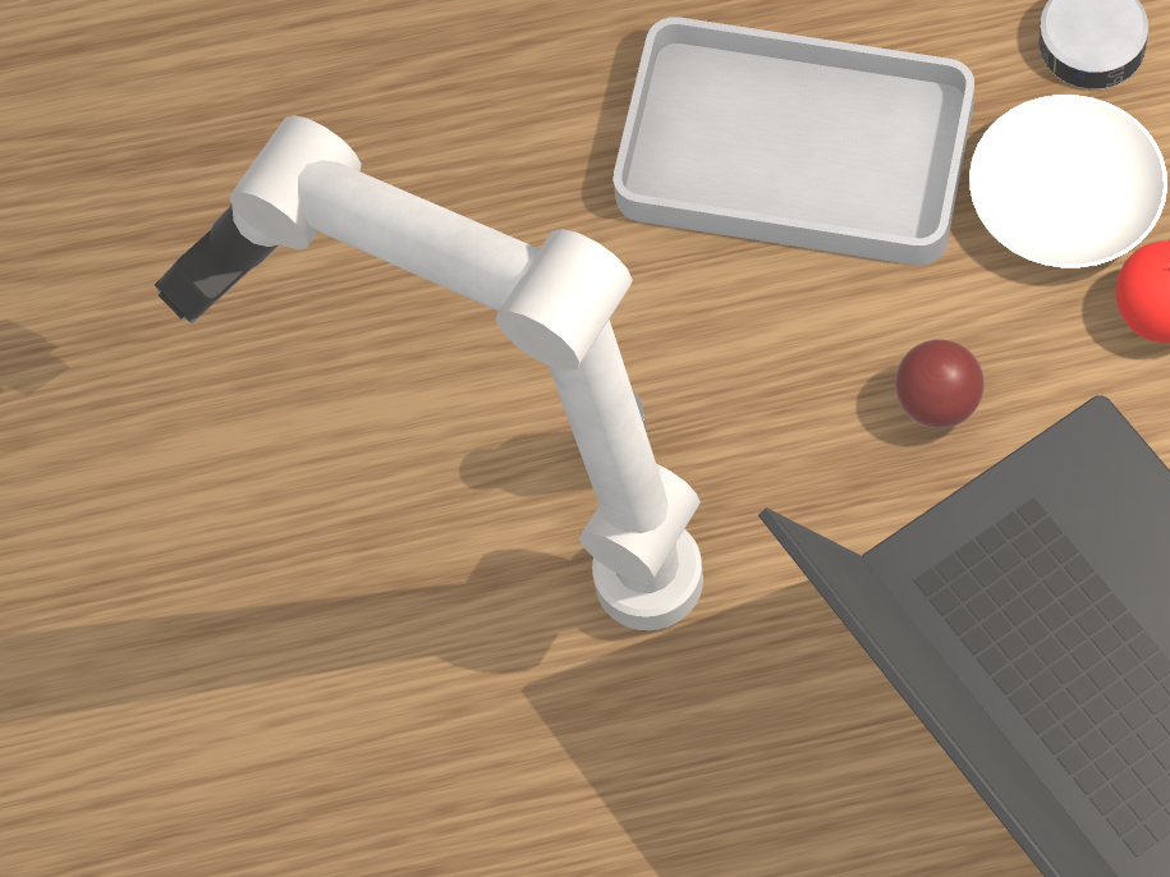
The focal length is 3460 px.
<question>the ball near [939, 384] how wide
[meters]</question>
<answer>Close to 0.07 meters.</answer>
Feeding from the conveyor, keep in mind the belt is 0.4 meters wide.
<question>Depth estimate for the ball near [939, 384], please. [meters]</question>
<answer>About 2.55 meters from the camera.</answer>
